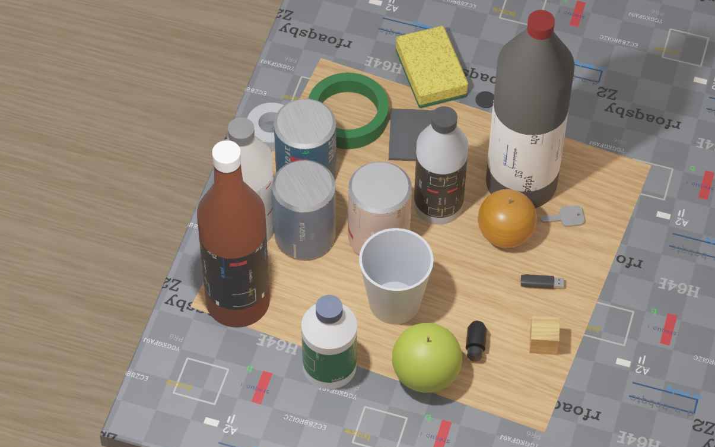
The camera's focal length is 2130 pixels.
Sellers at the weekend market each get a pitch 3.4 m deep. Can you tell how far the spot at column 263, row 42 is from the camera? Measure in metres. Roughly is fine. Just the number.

3.7

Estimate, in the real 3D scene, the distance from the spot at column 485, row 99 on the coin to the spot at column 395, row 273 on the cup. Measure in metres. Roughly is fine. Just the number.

0.3

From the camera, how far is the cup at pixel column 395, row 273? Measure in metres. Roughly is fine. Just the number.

2.5

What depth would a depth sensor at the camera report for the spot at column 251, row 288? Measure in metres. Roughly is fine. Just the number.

2.4

